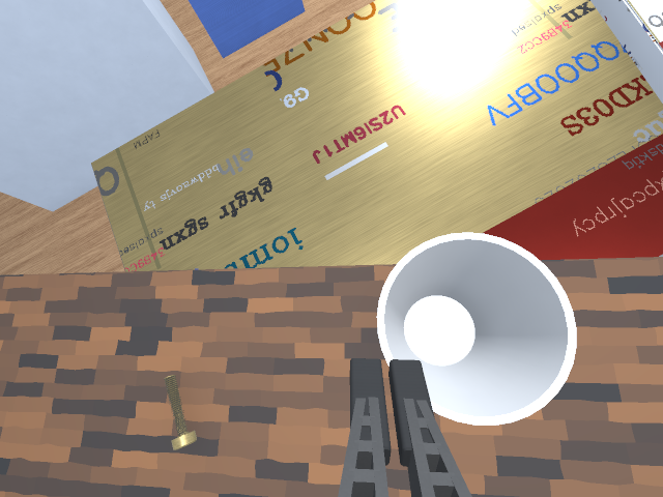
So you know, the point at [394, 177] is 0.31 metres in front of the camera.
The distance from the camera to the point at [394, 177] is 0.31 metres.
